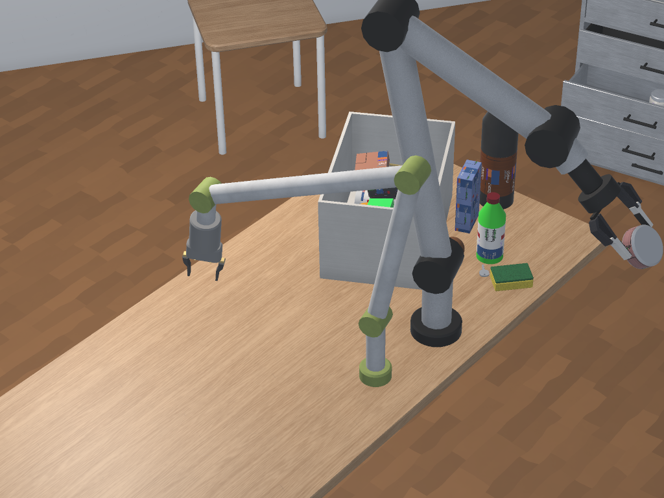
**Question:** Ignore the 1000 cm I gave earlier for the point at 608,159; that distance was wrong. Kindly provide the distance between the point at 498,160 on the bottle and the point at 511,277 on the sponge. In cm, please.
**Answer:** Approx. 32 cm

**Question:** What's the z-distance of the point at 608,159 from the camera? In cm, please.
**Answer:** Approx. 534 cm

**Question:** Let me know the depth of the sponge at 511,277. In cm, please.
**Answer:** Approx. 342 cm

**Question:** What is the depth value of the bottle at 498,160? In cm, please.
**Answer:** Approx. 359 cm

